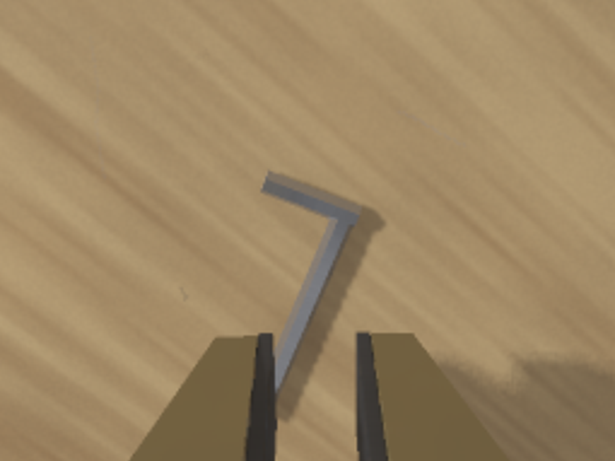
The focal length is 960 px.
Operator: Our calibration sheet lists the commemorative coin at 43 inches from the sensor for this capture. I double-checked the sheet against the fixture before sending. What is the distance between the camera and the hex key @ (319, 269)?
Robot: 5.8 inches
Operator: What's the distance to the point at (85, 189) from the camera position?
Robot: 5.8 inches
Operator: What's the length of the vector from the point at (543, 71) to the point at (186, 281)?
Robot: 2.5 inches
